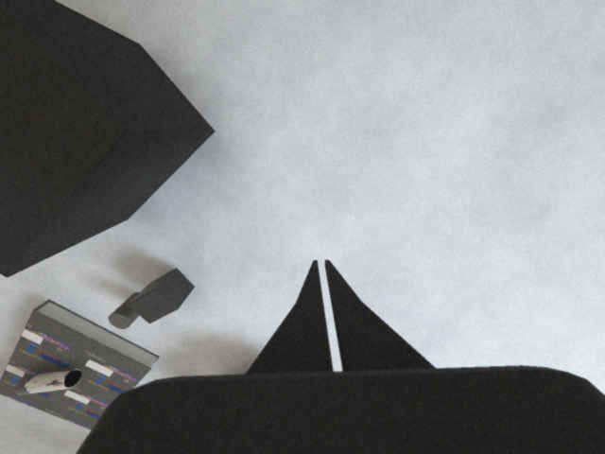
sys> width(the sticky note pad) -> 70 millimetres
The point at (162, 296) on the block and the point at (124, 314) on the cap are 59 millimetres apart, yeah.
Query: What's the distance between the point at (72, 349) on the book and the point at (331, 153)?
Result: 388 millimetres
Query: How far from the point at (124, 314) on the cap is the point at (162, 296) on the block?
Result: 59 millimetres
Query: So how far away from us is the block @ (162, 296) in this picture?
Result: 207 millimetres
